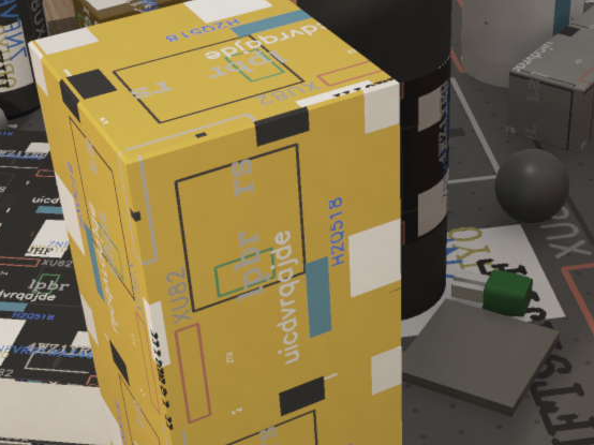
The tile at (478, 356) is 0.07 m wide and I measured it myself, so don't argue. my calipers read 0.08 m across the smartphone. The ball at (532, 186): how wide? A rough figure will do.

0.04 m

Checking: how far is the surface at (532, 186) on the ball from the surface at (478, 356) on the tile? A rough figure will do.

0.13 m

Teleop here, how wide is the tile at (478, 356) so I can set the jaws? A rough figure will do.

0.07 m

